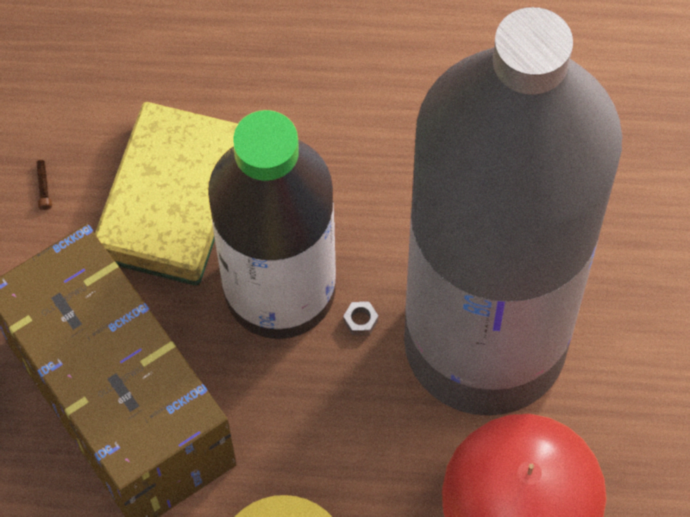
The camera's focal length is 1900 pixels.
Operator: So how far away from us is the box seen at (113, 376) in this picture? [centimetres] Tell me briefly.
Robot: Roughly 93.4cm from the viewpoint.
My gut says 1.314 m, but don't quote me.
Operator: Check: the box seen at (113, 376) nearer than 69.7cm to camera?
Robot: nope
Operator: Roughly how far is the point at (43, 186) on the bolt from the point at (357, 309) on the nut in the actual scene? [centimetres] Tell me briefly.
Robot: Straight line: 18.9cm.
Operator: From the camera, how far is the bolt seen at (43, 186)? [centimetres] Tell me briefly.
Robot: Somewhere near 105.3cm.
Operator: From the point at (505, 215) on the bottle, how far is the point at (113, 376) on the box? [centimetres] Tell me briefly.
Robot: Estimated: 24.5cm.
